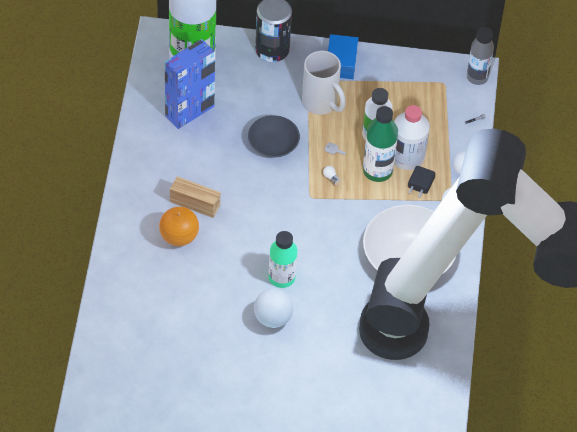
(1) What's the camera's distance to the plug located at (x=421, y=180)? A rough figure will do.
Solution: It's roughly 4.1 meters from the lens.
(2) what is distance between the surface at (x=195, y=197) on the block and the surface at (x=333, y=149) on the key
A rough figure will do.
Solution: Looks like 0.3 meters.
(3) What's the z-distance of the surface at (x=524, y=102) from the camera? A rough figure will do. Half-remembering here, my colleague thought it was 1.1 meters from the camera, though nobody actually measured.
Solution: 5.1 meters or so.
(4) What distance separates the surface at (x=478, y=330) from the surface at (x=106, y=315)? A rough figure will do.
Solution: Approximately 1.1 meters.
